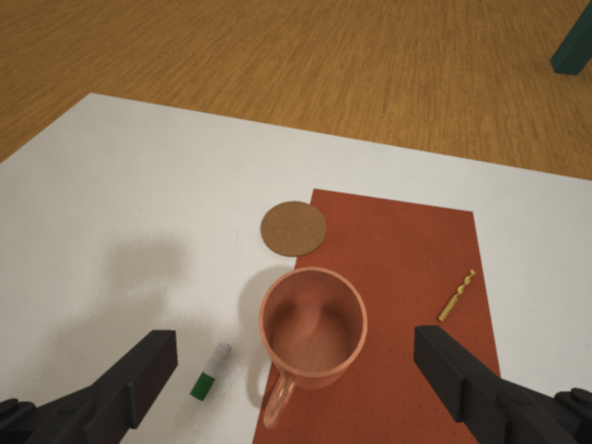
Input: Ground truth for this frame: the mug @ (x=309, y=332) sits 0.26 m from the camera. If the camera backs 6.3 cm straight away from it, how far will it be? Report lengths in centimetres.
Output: It works out to 32.3 cm.
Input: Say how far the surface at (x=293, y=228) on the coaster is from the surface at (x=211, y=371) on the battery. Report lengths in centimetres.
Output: 16.2 cm
